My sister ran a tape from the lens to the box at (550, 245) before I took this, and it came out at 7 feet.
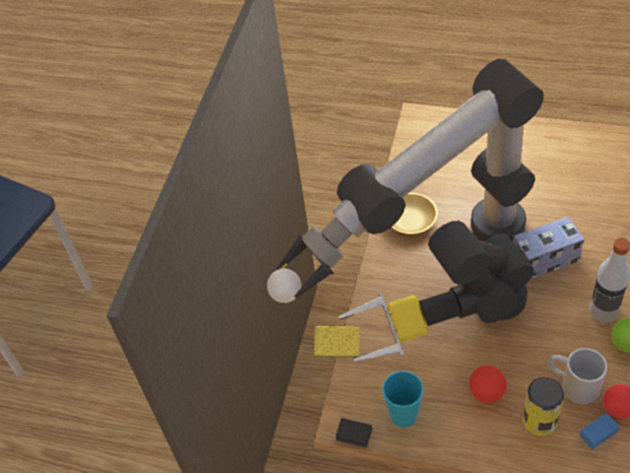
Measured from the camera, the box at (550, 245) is 7 feet away.
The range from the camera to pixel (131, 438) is 10 feet.
